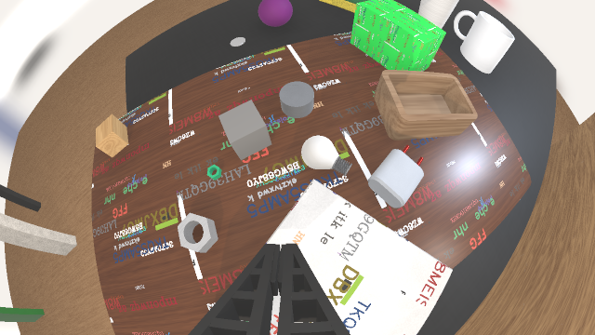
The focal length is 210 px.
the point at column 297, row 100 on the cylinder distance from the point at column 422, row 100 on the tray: 16 centimeters
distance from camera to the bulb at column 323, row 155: 18 centimeters
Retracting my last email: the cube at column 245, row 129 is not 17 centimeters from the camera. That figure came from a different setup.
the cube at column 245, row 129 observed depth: 18 centimeters
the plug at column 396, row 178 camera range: 17 centimeters
